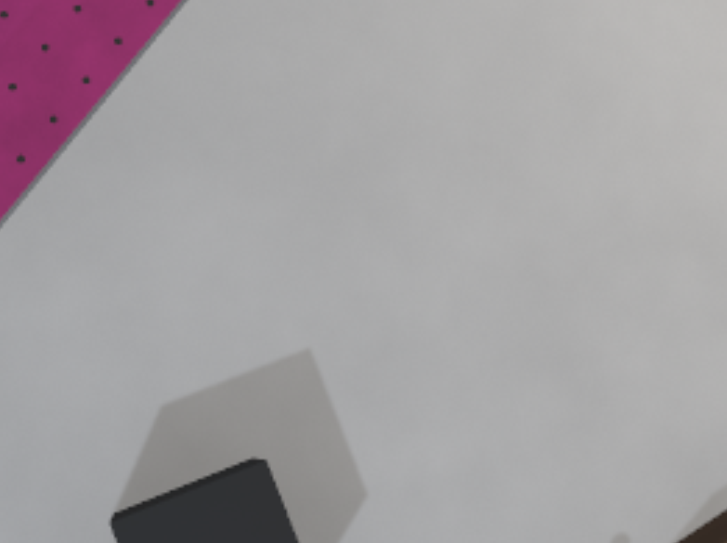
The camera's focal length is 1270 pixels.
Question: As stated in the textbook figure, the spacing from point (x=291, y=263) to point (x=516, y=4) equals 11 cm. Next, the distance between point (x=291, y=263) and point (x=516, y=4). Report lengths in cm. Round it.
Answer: 11 cm

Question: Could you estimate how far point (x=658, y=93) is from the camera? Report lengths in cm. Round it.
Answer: about 42 cm

